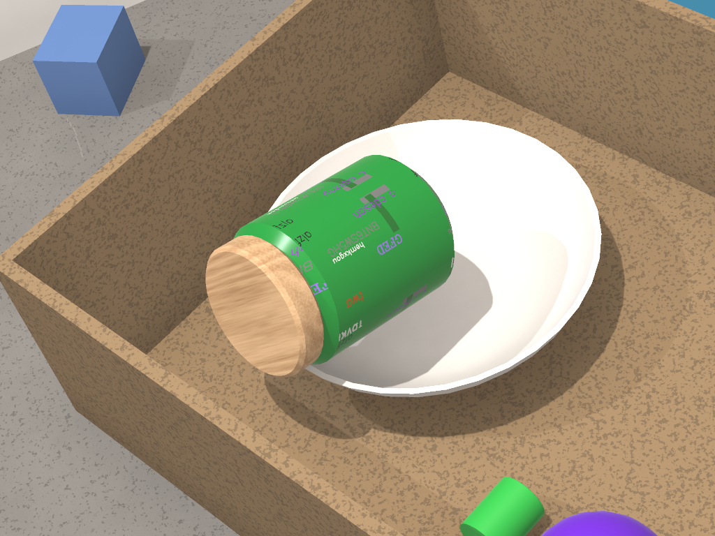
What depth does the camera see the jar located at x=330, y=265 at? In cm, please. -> About 69.8 centimeters
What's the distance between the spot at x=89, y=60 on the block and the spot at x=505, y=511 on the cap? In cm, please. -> About 39.1 centimeters
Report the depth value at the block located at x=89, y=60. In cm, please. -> About 92 centimeters
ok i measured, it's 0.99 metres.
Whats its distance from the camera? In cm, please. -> 99 centimeters
